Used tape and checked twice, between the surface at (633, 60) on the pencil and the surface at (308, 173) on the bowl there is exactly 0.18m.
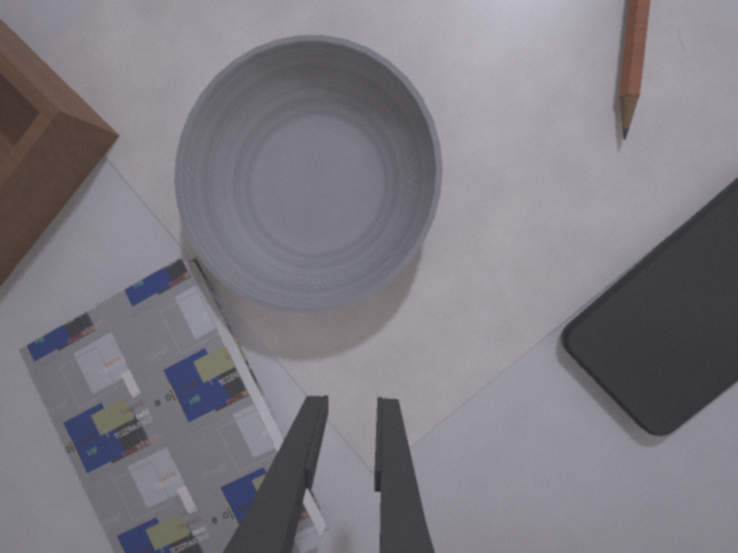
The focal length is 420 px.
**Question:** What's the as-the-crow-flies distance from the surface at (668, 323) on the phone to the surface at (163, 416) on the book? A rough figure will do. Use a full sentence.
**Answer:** The straight-line distance between the surface at (668, 323) on the phone and the surface at (163, 416) on the book is 0.28m.

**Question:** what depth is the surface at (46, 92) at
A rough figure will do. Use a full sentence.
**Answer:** The surface at (46, 92) has a depth from the camera of 0.23m.

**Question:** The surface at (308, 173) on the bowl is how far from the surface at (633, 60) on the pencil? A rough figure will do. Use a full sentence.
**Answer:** The segment joining the surface at (633, 60) on the pencil and the surface at (308, 173) on the bowl has a length of 0.18m.

